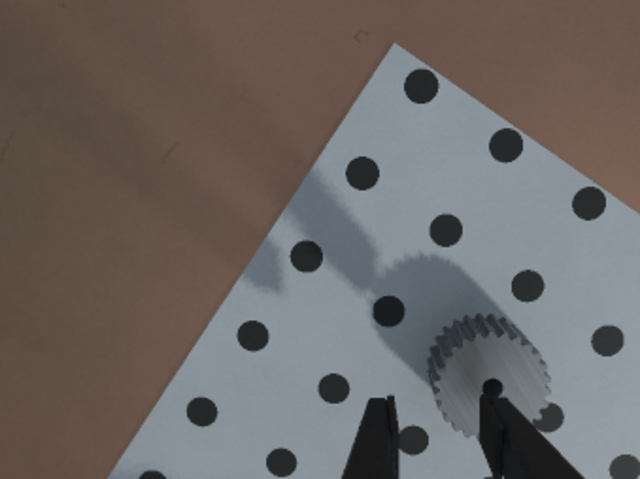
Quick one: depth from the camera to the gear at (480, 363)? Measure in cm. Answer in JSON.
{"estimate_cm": 16.4}
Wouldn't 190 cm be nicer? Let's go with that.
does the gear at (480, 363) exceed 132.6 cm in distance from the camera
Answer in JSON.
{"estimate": false}
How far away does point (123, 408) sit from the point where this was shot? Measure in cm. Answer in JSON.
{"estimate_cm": 19.5}
